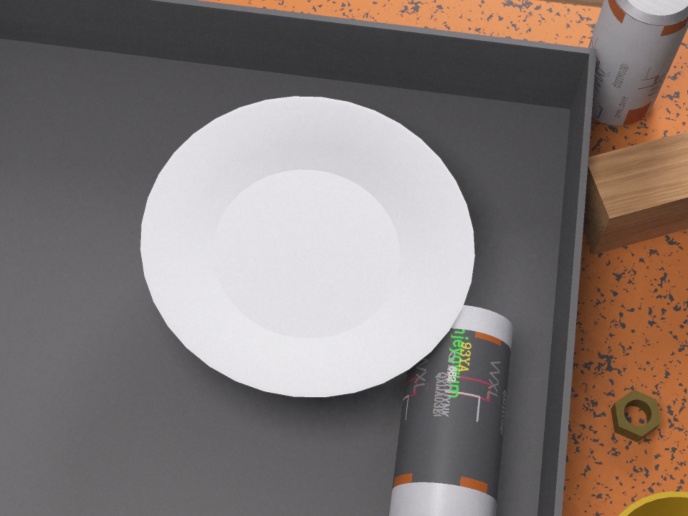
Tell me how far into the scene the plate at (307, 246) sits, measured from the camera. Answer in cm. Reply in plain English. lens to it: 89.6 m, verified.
That 89.6 m doesn't fit this picture. I'd estimate 89.6 cm.
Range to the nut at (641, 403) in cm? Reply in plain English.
Somewhere near 90.7 cm.
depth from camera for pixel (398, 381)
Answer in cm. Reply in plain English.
Looks like 91.5 cm.
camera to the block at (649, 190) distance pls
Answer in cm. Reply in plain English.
Depth: 90.9 cm.
